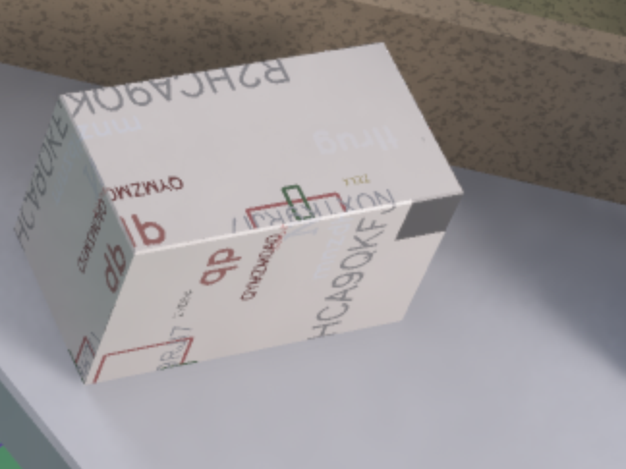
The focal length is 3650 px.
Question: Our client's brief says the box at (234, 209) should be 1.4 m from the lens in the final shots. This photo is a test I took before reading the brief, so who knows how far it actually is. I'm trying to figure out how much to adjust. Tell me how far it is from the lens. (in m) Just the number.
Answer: 1.23

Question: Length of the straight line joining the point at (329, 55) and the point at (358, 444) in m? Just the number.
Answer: 0.14

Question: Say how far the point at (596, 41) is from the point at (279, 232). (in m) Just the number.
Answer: 0.16

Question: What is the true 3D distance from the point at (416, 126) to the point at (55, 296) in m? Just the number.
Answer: 0.14

